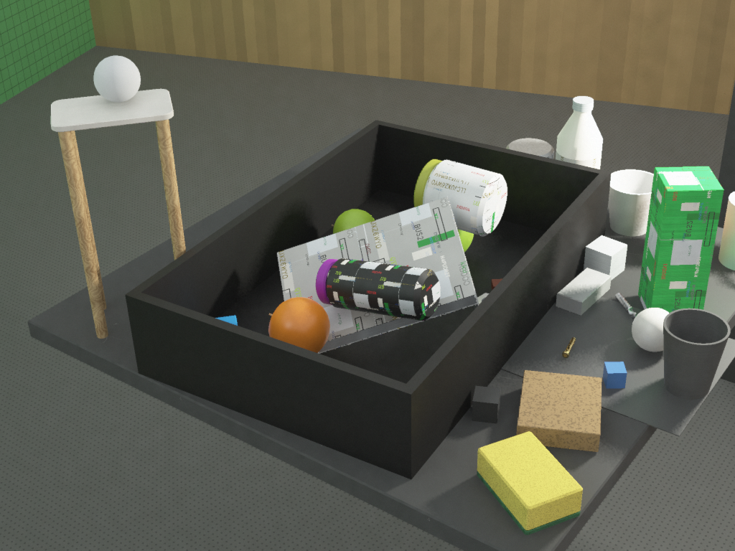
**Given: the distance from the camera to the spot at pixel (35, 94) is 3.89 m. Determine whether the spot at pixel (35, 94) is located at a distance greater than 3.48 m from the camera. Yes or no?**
yes

